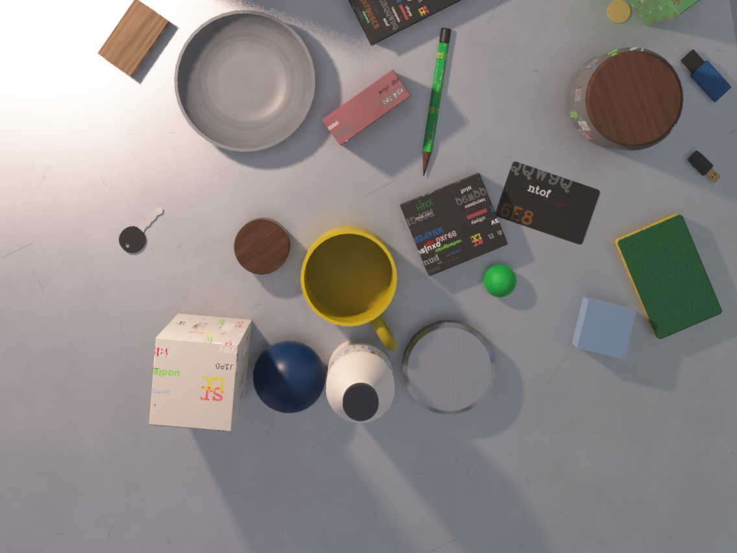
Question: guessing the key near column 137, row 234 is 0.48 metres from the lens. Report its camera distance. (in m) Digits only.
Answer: 1.96

